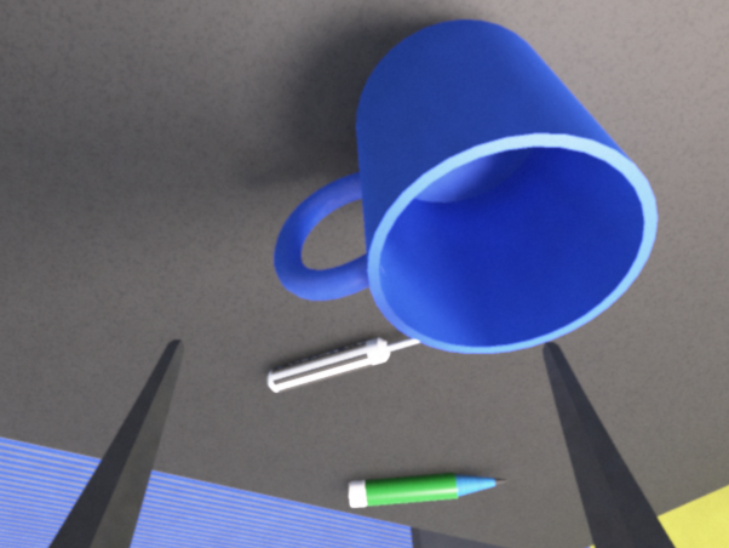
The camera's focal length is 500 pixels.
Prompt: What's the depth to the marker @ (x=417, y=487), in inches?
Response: 15.4 in.

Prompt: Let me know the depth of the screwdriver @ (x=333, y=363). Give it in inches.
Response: 11.2 in.

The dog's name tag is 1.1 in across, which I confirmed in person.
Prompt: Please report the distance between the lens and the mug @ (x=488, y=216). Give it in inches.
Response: 8.2 in.

